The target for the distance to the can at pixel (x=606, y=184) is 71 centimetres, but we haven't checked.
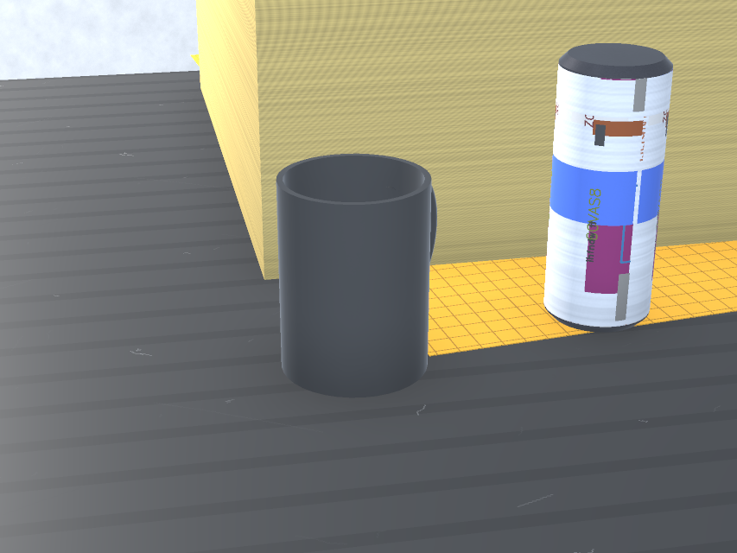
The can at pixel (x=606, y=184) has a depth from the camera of 60.2 centimetres.
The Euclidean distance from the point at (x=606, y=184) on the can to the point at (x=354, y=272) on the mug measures 13.4 centimetres.
